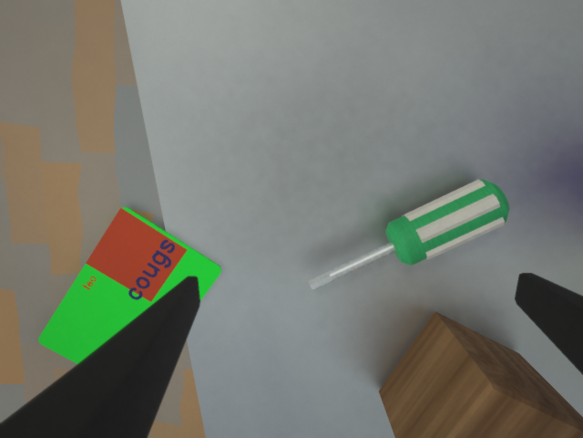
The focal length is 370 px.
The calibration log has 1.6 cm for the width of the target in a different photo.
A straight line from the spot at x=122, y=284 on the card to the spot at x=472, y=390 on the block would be 15.8 cm long.
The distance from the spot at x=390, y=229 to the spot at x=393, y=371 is 8.3 cm.
